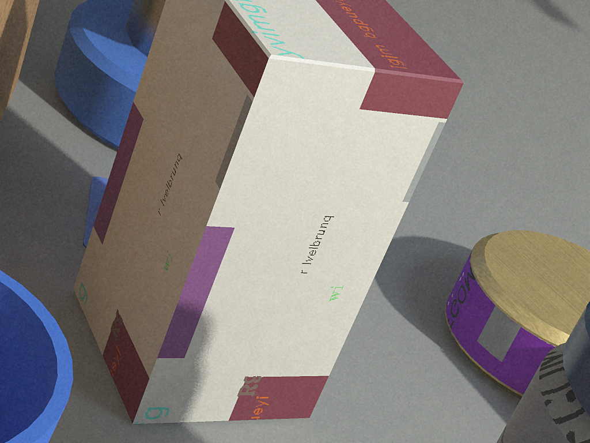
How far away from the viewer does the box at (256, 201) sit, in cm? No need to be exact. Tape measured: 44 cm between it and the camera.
44
